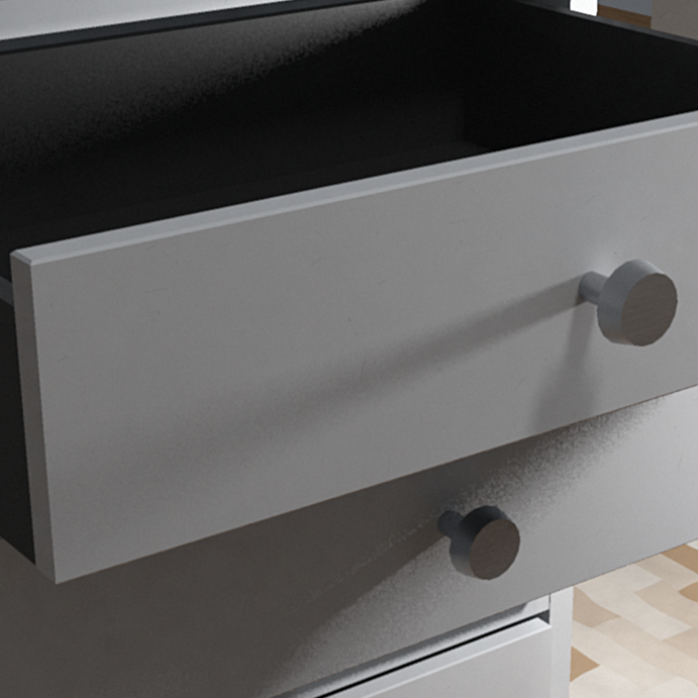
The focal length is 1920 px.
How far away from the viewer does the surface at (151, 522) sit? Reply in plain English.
I'd estimate 54.4cm.
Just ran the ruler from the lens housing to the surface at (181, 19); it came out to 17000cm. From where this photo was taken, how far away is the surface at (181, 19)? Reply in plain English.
It looks closer to 112.6cm, so I'd double-check that 17000cm.
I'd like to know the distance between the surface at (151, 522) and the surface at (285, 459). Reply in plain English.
Close to 4.6cm.
